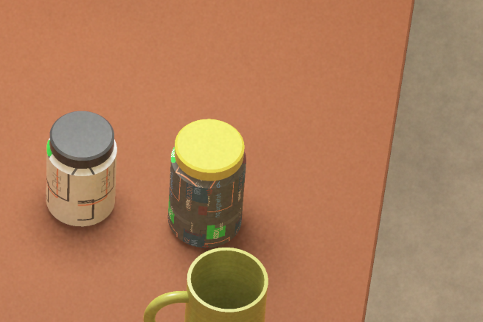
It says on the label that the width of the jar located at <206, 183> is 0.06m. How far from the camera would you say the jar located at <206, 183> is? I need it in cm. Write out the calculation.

Real size ~ 6.0 cm (your figure)
Endpoints: (169, 181), (243, 185)
Size in pixels = sqrt((243 - 169)**2 + (185 - 181)**2) = 74 px
Focal length ~ 3430 px
Depth = focal length * real size / size in pixels = 3430 * 6.0 / 74 = 278.1 cm
